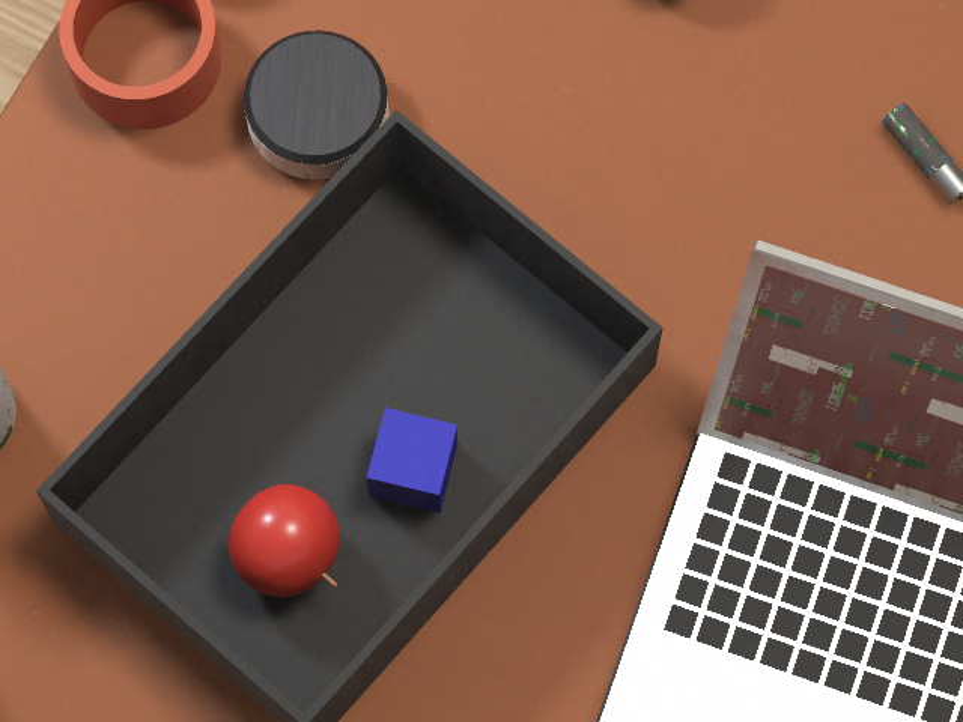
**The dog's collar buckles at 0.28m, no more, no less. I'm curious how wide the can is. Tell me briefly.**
The width of the can is 0.09m.

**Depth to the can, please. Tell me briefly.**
The scene depth at the can is 1.77m.

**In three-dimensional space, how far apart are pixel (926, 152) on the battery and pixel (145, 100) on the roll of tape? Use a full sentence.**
Pixel (926, 152) on the battery and pixel (145, 100) on the roll of tape are 0.46m apart.

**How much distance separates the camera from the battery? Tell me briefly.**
Along the camera's viewing axis, the battery is 1.78m out.

